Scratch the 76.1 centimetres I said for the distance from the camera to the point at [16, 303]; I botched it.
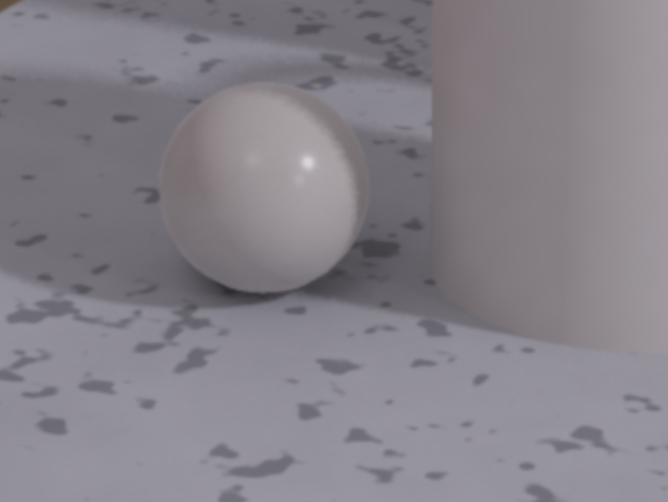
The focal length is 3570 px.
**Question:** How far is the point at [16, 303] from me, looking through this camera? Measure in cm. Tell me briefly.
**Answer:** Approximately 67.6 centimeters.

